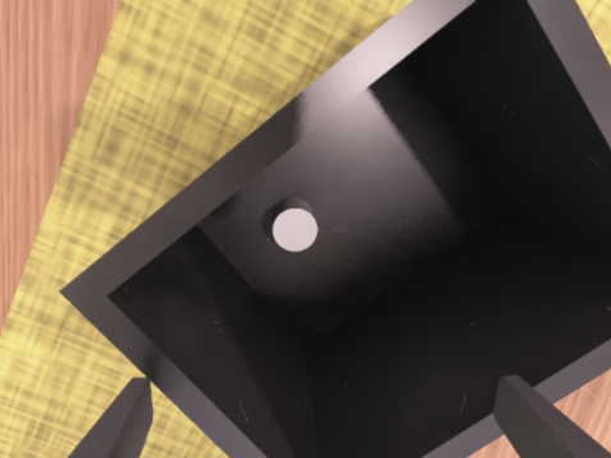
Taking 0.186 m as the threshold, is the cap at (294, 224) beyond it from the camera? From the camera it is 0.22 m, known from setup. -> Yes
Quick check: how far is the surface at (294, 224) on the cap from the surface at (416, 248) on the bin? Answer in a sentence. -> It comes to 0.085 m.
